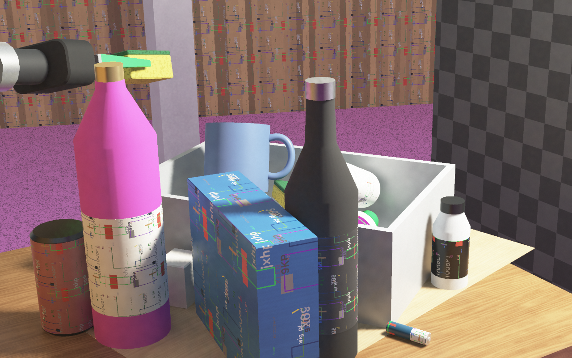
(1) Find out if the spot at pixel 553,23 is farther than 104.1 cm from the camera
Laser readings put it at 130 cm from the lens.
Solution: yes
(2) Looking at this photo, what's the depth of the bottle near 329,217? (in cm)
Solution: That's 85.6 cm.
